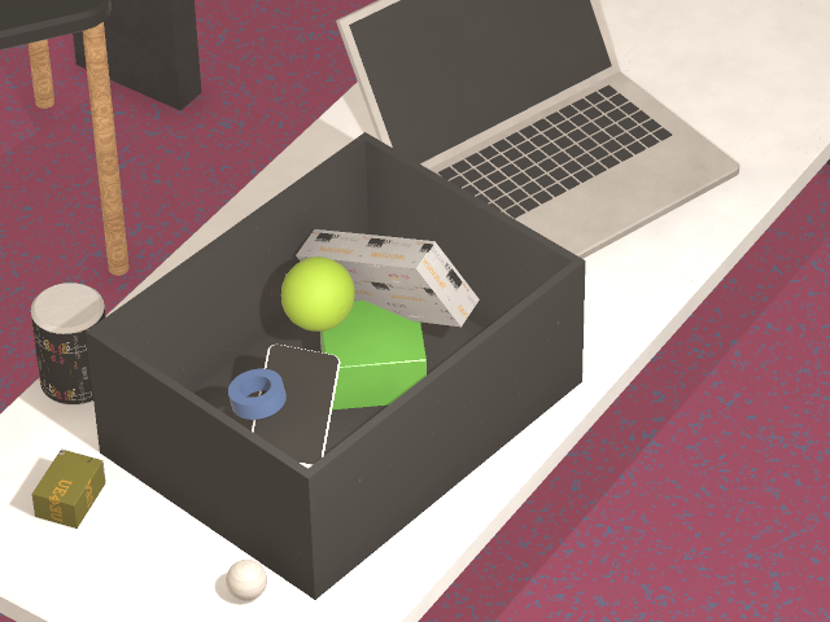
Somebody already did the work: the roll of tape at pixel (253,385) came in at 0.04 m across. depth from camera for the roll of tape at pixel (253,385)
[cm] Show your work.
Actual span = 4.0 cm (given)
Edge pixels: (231, 400), (282, 387)
Apparent span = √((282 − 231)² + (400 − 387)²) = 53 px
Focal length ≈ 3300 px
Depth = focal length × actual span / apparent span = 3300 × 4.0 / 53 = 249.1 cm
